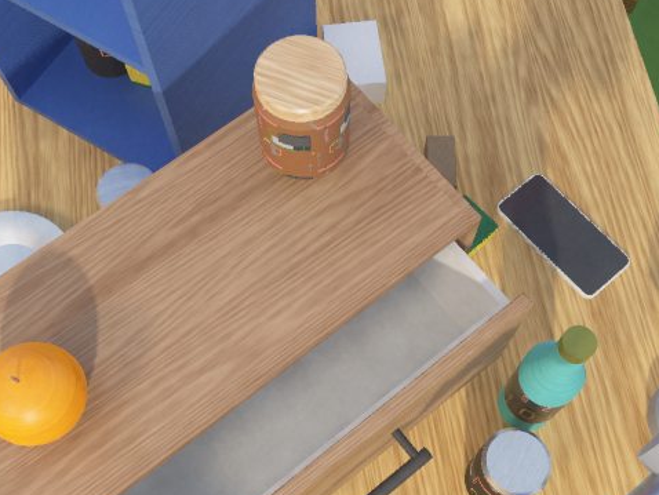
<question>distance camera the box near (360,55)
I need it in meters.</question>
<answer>1.07</answer>
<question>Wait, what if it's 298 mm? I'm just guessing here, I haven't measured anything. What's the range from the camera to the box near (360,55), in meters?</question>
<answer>1.07</answer>
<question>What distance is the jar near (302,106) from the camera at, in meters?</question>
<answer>0.599</answer>
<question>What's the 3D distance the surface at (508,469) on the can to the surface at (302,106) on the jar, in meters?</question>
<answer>0.406</answer>
